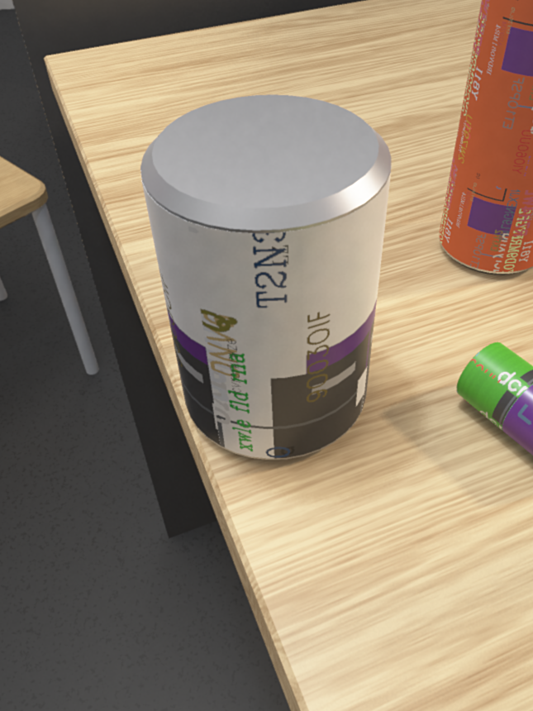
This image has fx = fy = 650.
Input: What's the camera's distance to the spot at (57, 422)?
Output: 1.367 m.
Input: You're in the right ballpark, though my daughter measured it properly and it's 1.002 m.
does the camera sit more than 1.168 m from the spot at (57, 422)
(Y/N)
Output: N.
